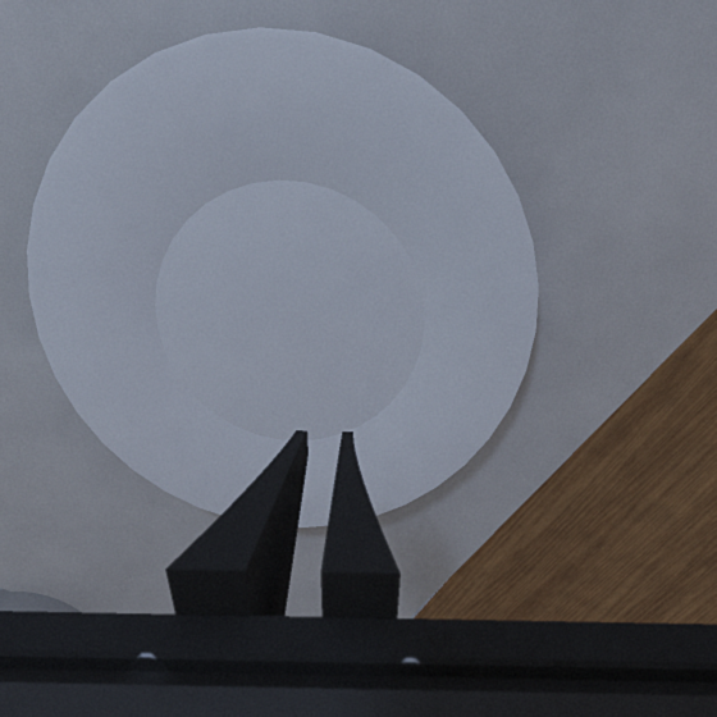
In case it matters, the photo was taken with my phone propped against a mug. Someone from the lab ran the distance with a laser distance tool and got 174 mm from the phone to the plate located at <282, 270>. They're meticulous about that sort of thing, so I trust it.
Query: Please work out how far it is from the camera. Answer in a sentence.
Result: That's given as 174 mm.
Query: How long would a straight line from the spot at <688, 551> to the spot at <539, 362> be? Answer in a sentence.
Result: It comes to 1243 mm.
